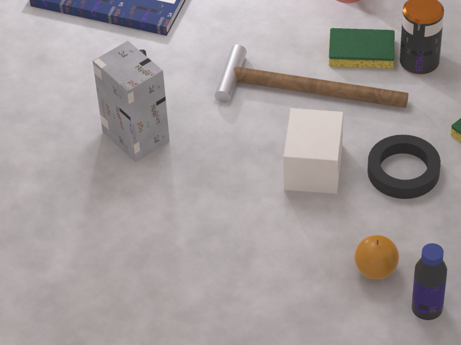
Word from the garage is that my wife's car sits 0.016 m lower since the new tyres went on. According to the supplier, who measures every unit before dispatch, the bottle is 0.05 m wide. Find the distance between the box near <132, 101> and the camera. Roughly 2.6 m.
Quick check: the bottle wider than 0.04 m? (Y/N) Y.
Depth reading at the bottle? Roughly 2.42 m.
